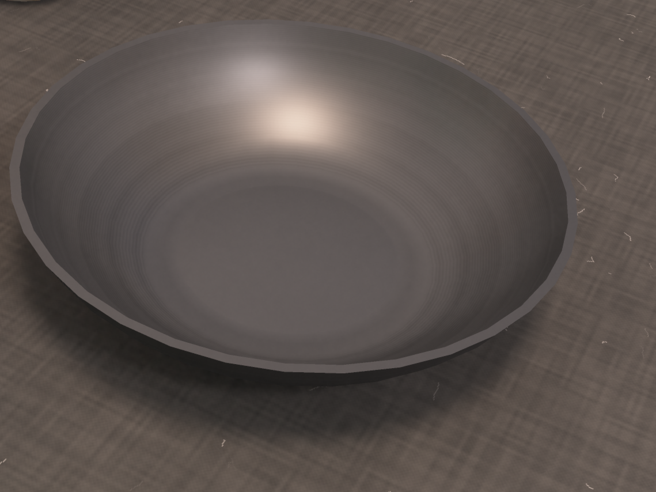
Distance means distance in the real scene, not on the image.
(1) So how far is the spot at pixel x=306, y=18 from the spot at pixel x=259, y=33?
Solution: 9.2 centimeters
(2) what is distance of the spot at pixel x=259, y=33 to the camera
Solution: 44.2 centimeters
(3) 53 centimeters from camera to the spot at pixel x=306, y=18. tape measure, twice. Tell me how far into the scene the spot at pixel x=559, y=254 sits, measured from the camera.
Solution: 36 centimeters
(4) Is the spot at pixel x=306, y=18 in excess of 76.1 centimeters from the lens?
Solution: Nope
